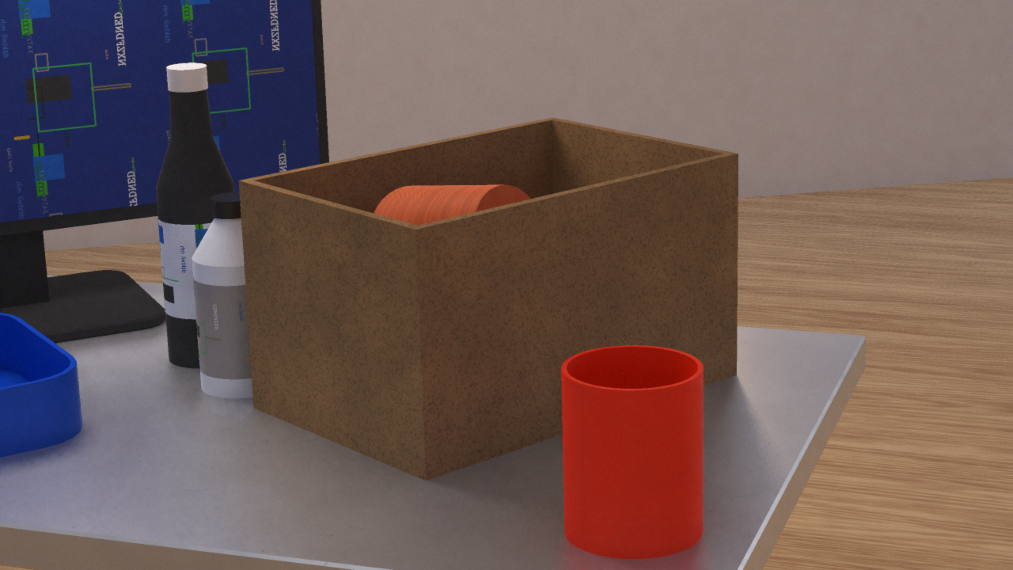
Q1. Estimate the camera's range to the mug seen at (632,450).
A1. 44.9 in

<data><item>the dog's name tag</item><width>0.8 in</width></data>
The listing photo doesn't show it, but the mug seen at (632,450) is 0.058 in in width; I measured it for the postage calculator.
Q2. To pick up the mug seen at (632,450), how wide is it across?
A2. Roughly 3.2 in. The 0.058 in figure must have the wrong number or unit.

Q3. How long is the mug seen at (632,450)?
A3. 5.3 in

